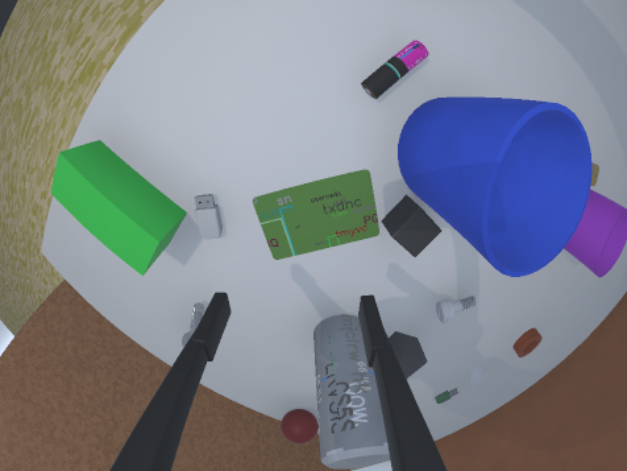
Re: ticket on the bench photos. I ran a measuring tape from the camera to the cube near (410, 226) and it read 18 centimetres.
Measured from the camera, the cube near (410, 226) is 18 centimetres away.
